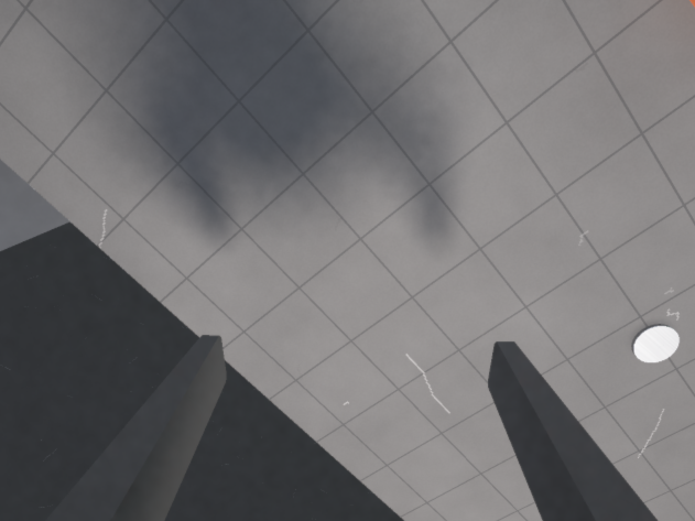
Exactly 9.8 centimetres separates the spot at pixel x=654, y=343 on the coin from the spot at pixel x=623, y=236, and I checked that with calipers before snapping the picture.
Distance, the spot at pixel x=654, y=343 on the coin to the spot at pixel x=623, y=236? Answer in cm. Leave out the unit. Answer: 9.8
